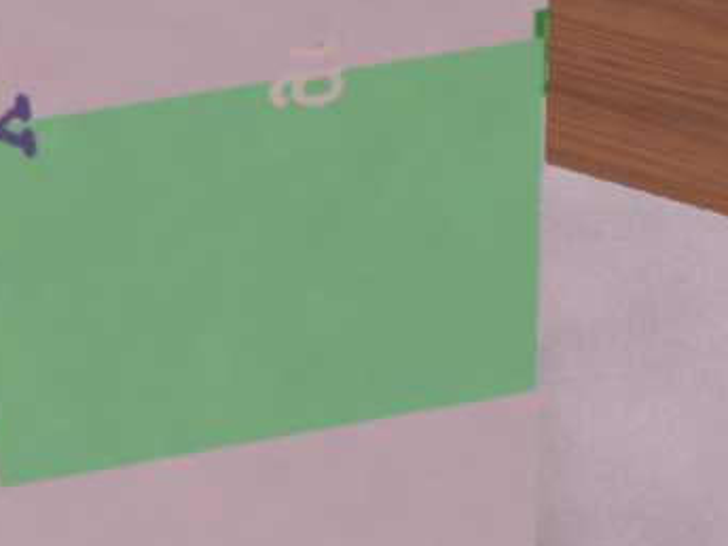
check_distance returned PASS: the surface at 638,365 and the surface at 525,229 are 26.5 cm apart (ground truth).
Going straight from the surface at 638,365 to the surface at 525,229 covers 26.5 cm.
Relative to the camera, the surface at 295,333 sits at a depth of 21.1 cm.
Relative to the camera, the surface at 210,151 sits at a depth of 19.5 cm.
